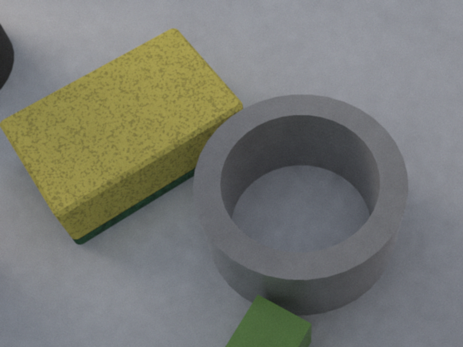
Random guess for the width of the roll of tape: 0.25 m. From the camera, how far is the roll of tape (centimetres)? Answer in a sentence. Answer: The camera sees the roll of tape at a depth of 34.2 centimeters.
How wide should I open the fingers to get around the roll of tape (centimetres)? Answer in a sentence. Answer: The span of the roll of tape from edge to edge is 10 centimeters.
